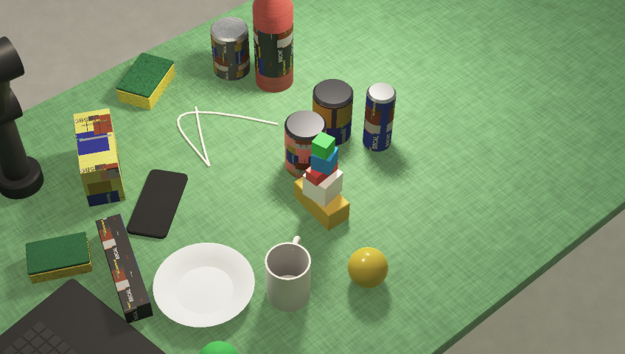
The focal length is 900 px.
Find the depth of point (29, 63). roughly 3.01 m
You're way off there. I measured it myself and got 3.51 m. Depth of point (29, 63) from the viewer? 3.51 m
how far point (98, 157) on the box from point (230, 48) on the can roughly 0.41 m
